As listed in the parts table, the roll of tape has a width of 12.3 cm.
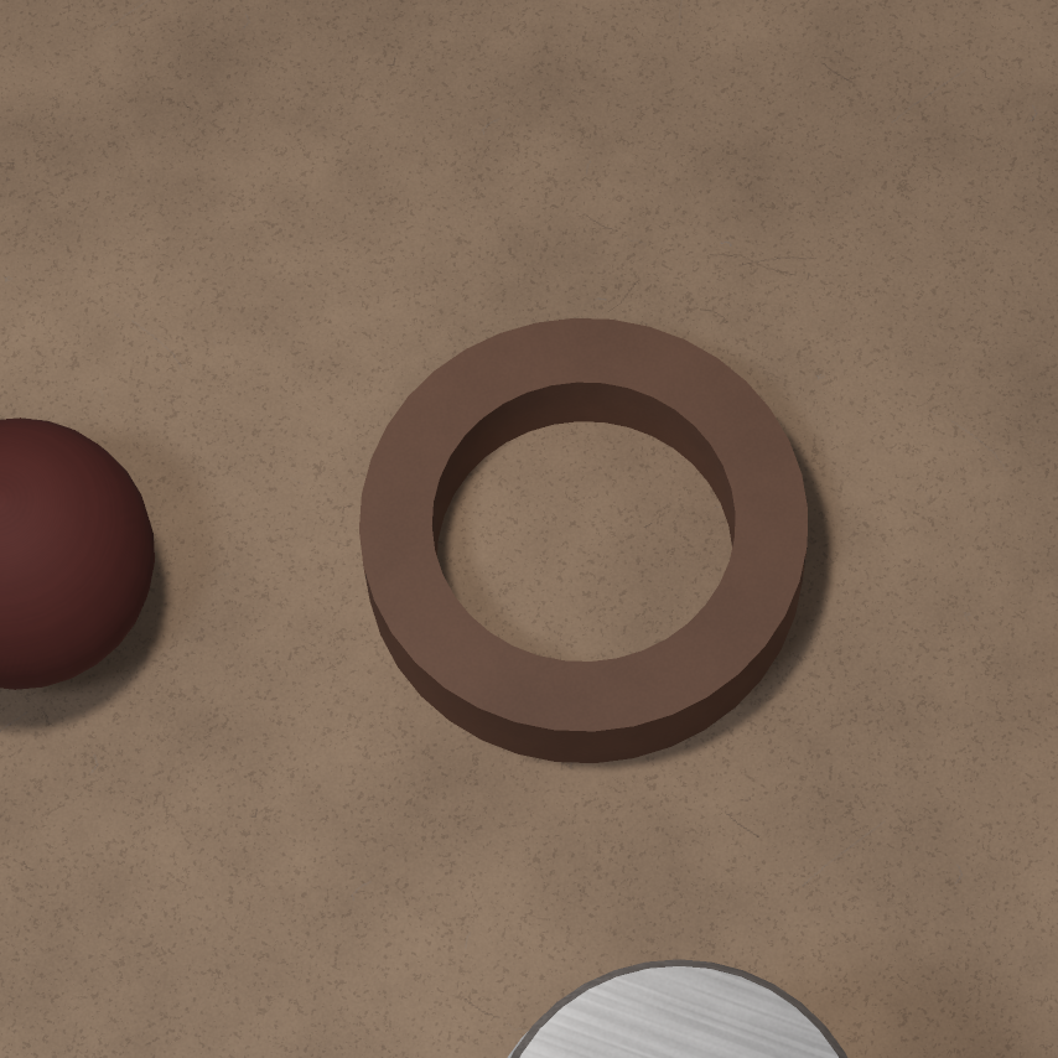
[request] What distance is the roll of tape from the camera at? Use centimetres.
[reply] 95.6
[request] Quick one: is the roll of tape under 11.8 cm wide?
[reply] No.
